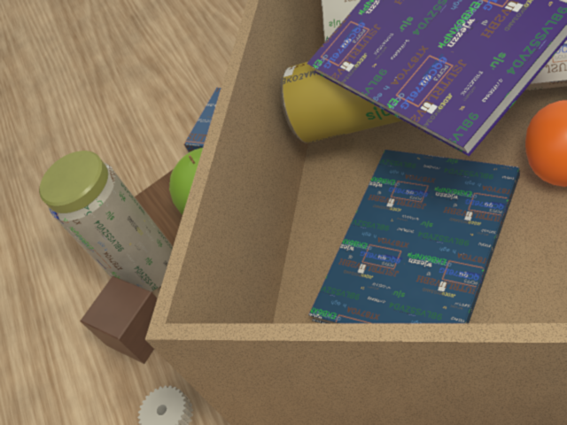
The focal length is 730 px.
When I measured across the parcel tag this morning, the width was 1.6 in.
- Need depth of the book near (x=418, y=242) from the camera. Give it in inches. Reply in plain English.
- The depth is 25.2 in.
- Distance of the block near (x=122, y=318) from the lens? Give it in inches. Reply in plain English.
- 25.5 in or so.
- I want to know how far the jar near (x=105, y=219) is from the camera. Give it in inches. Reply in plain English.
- I'd estimate 24.9 in.
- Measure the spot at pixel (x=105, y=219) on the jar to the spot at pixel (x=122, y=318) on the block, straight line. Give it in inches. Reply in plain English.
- Looks like 3.5 in.
